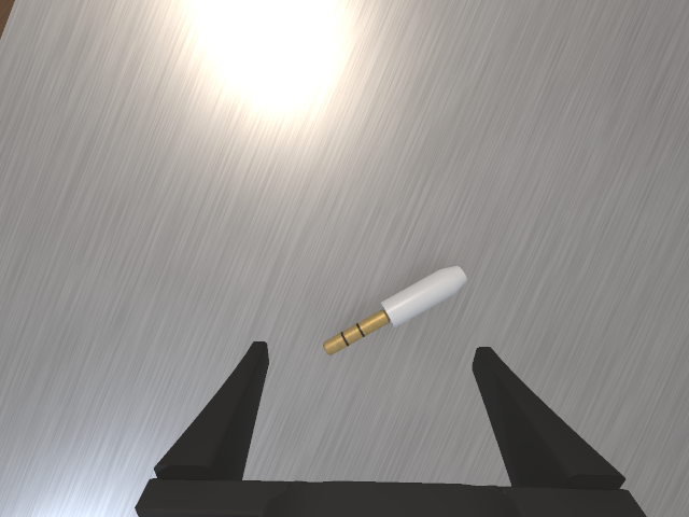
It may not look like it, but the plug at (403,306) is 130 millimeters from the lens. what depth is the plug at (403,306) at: From what you told me, 130 millimeters.
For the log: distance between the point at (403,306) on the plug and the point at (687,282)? Straight line: 130 millimeters.
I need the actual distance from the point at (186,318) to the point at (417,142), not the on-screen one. It comes to 123 millimeters.
